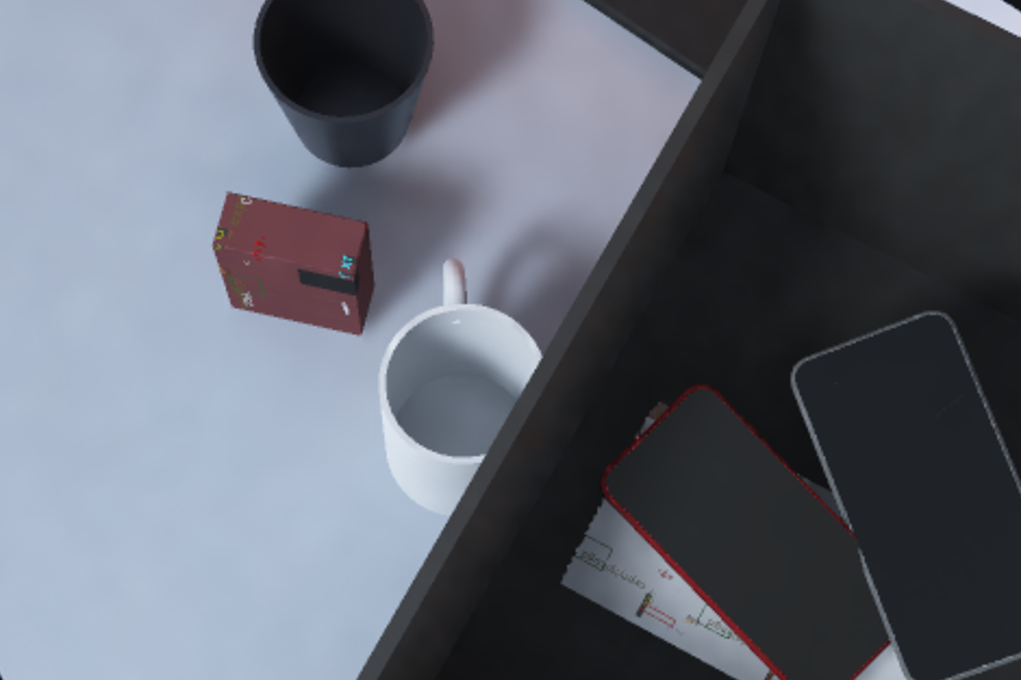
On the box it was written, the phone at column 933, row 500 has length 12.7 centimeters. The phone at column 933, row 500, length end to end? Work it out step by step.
Real size = 12.7 cm (as stated)
Answer: 12.7 cm
